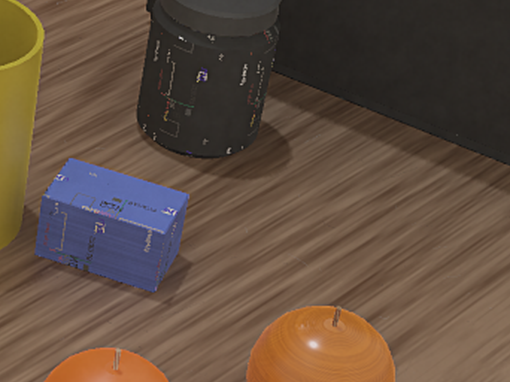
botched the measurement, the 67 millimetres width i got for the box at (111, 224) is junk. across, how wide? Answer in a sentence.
The width across the box at (111, 224) works out to 74 millimetres.

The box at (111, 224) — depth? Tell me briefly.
The scene depth at the box at (111, 224) is 951 millimetres.

